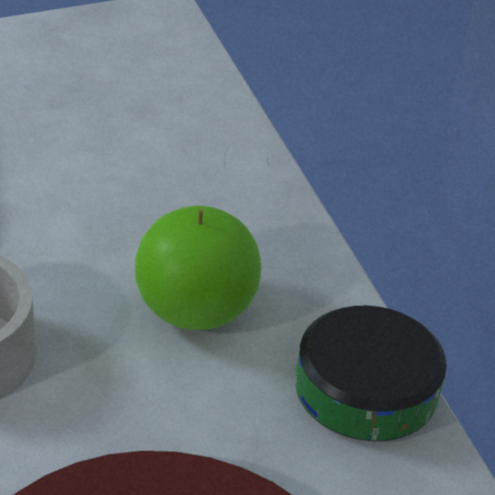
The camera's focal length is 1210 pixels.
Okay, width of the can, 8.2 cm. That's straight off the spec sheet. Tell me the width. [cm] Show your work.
Physical size = 8.2 cm (given)
There's nothing to calculate: the width is 8.2 cm.
